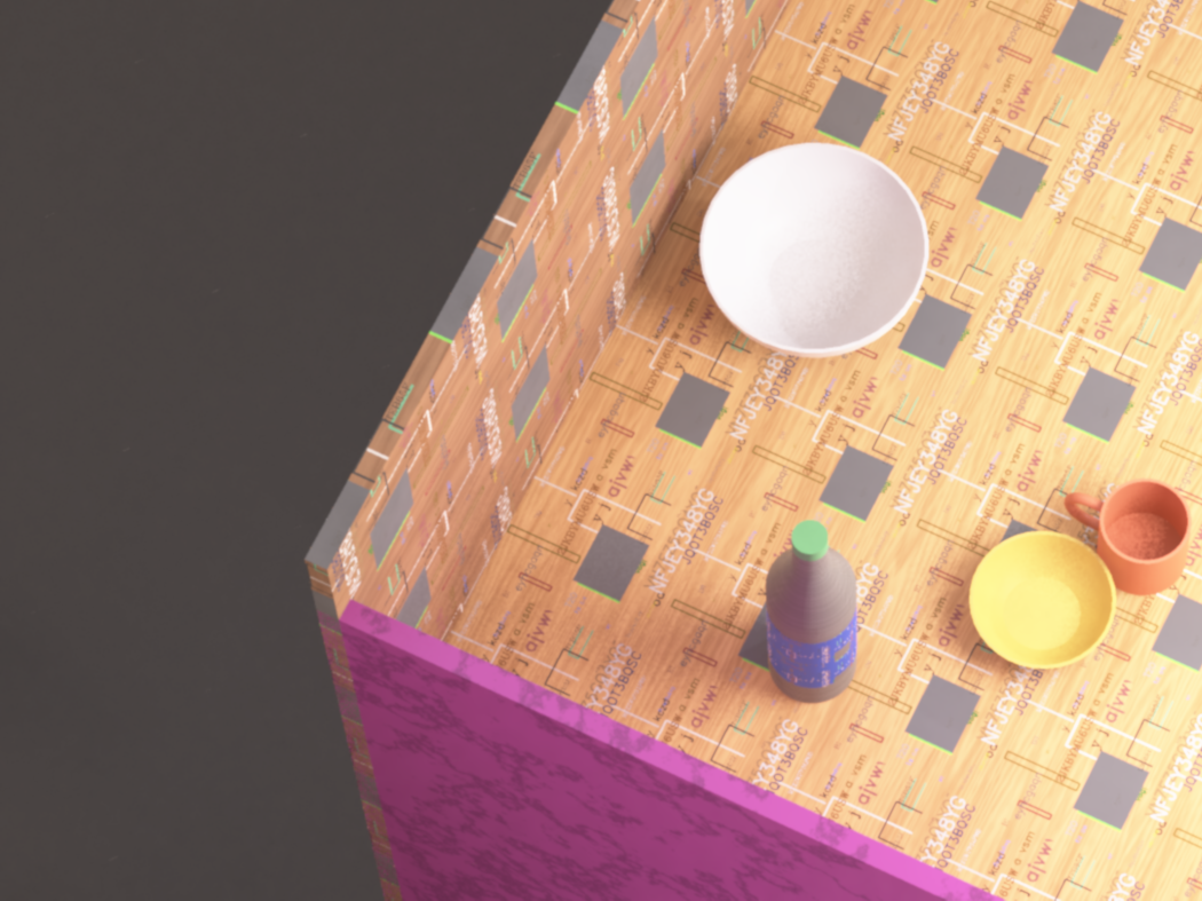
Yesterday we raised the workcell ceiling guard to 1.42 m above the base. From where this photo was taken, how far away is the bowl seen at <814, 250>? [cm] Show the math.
Actual size ≈ 19.8 cm
Opposite edges: (701, 250), (927, 250)
Size in the image = 927 - 701 = 226 px
Focal length ≈ 6170 px
Depth = focal length · actual size / size in the image = 6170 · 19.8 / 226 = 540.6 cm
